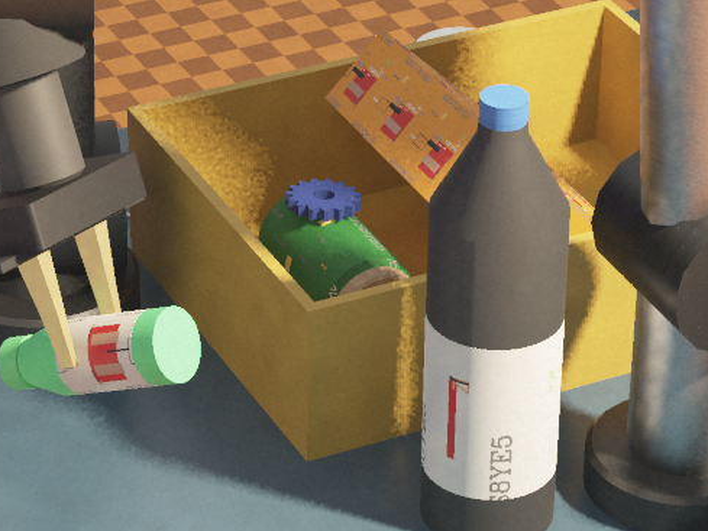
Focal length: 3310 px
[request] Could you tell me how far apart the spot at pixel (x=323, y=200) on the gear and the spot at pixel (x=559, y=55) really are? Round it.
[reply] 0.3 m
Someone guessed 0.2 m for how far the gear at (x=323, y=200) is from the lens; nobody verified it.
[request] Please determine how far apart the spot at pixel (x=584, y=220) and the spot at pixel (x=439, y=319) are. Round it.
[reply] 0.3 m
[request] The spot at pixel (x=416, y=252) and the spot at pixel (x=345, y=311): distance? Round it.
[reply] 0.3 m
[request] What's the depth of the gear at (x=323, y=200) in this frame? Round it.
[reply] 2.3 m
